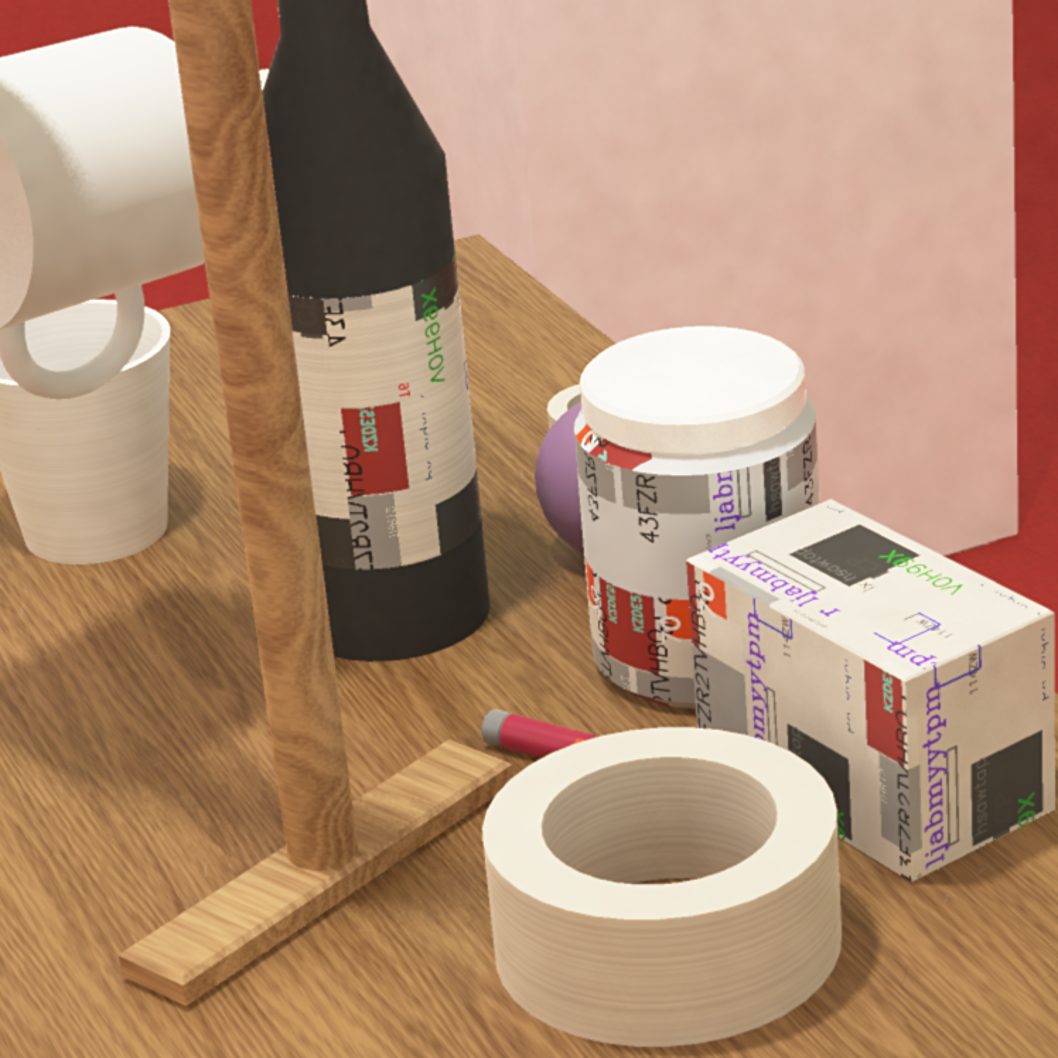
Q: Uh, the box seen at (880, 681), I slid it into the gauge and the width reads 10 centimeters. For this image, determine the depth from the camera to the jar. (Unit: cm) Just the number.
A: 133.1
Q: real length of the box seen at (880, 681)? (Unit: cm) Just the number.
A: 16.3
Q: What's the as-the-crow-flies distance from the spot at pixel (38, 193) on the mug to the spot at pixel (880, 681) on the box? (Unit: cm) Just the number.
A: 36.3
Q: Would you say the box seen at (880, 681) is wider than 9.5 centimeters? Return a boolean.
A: True
